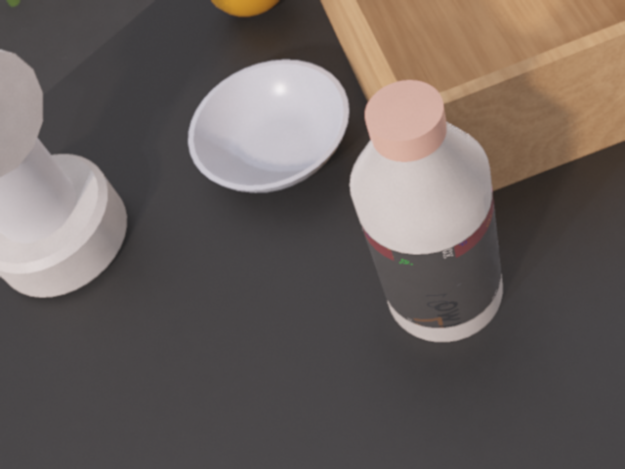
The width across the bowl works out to 9.5 cm.
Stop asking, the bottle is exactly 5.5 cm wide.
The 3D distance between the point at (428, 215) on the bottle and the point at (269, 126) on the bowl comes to 20.1 cm.
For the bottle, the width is 5.5 cm.
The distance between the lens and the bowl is 51.6 cm.
